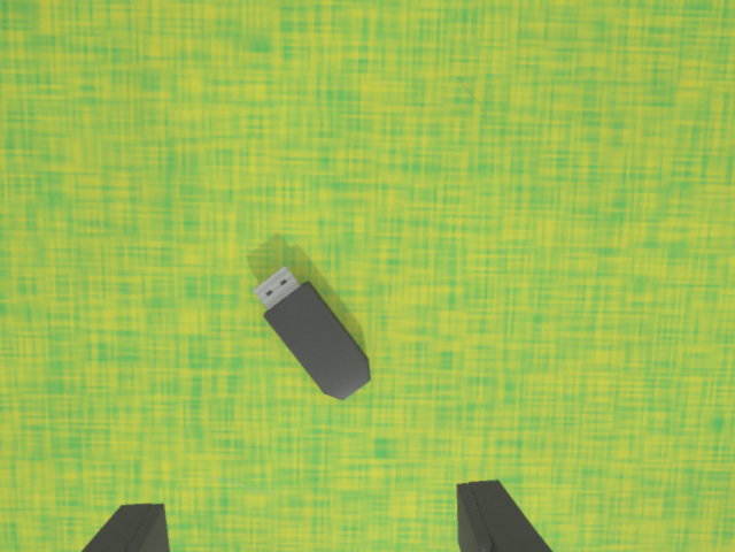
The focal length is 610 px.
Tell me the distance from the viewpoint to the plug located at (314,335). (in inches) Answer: ~8.3 inches.
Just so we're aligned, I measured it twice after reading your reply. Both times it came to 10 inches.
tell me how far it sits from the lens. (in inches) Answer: 10 inches.
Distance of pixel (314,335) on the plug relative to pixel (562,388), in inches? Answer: ~4.4 inches.
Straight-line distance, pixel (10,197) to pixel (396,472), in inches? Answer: ~8 inches.
